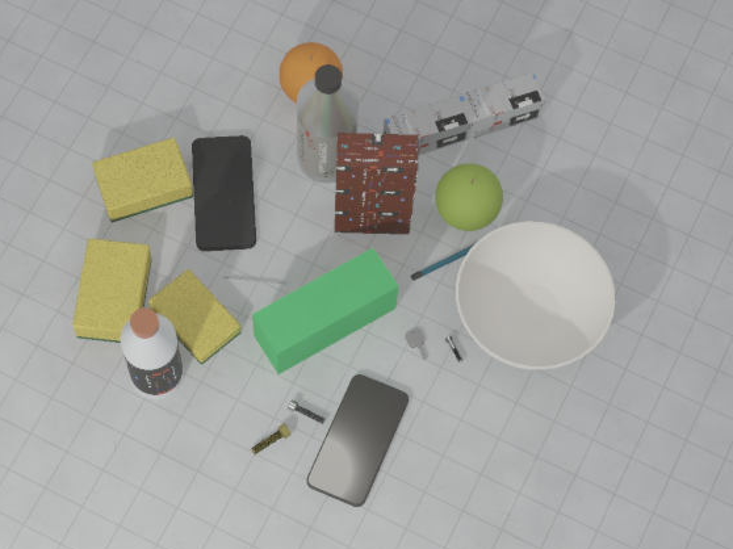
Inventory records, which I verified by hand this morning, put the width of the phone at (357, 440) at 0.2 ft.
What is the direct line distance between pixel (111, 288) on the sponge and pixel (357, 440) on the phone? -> 1 ft
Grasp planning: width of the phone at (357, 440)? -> 0.2 ft
